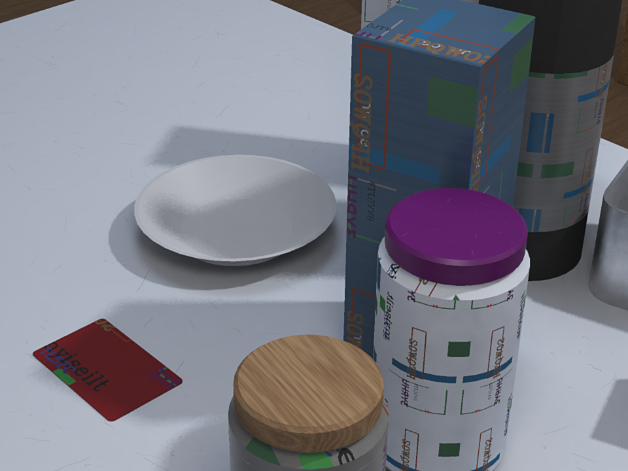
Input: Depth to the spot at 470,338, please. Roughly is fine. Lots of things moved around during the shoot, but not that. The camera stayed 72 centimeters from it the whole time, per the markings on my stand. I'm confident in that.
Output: It's 72 centimeters away.
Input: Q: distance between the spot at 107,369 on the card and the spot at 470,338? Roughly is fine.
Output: I get 31 centimeters.
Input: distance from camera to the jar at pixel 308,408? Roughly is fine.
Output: Depth: 64 centimeters.
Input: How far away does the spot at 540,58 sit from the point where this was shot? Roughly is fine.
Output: That's 89 centimeters.
